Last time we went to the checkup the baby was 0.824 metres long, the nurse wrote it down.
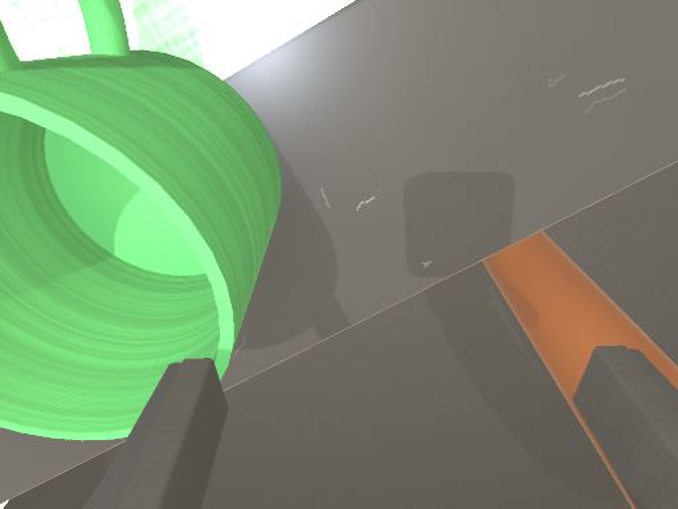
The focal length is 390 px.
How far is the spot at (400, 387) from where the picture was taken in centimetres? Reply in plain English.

About 115 centimeters.

